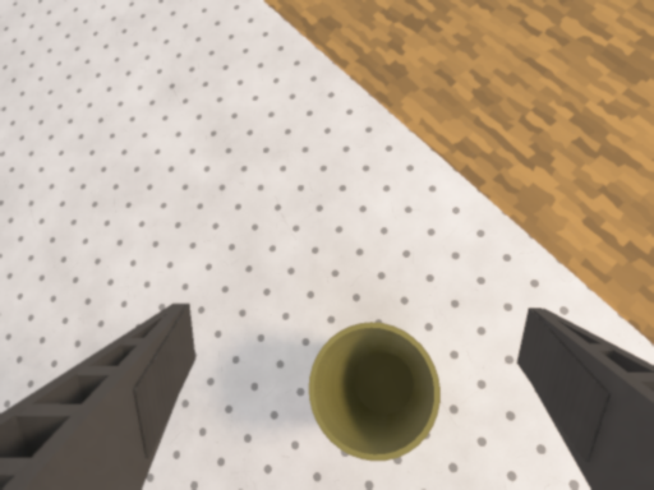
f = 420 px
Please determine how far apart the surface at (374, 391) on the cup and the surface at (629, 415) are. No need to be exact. 23 cm
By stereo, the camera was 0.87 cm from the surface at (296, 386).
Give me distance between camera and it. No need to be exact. About 31 cm, going by the photo. Is 0.87 cm a typo?
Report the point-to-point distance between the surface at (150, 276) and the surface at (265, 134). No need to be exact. 16 cm
